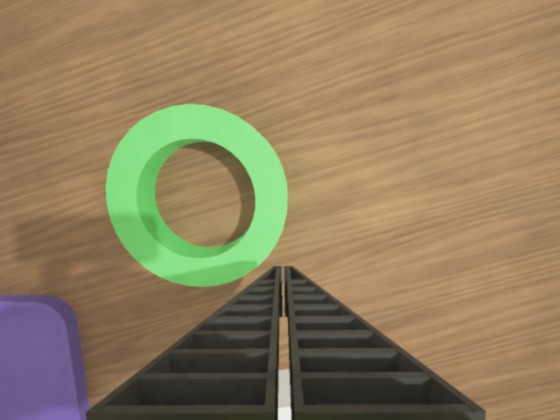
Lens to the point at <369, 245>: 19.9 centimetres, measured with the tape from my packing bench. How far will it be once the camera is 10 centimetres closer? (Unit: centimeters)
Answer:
That comes to 9.9 centimetres.
